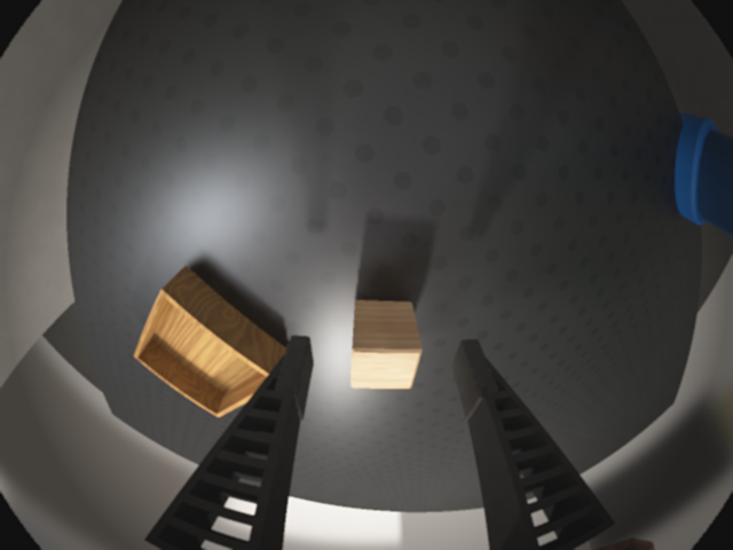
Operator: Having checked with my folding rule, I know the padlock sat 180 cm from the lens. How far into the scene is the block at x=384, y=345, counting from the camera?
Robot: Approximately 10.9 cm.
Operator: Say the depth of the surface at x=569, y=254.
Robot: Close to 12.3 cm.
